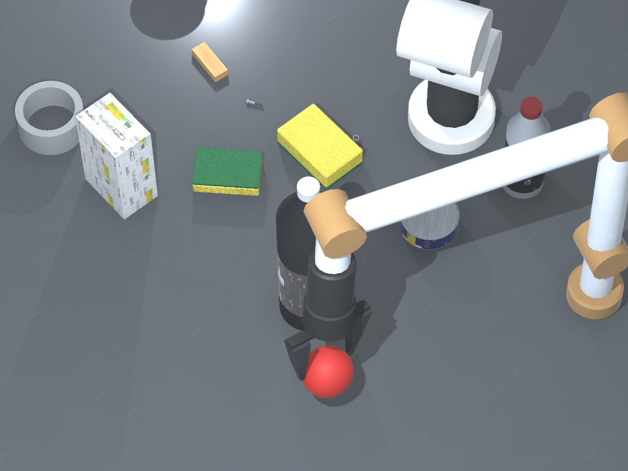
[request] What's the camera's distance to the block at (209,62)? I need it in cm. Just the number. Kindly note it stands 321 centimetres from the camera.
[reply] 321
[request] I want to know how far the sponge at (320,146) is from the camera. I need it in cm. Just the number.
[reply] 312
